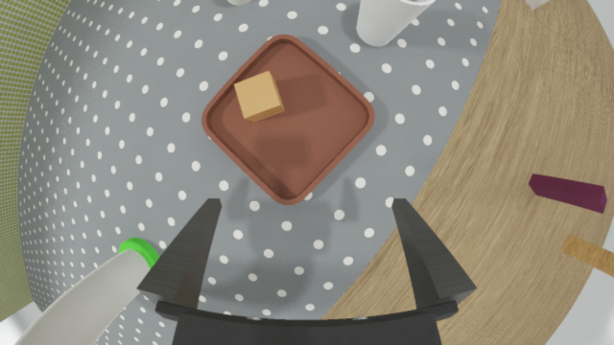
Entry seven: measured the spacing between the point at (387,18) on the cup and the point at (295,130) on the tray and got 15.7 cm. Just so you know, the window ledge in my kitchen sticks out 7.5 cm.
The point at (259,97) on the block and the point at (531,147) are 184.5 cm apart.
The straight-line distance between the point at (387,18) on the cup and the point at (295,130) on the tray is 15.7 cm.
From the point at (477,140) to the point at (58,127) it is 171.7 cm.
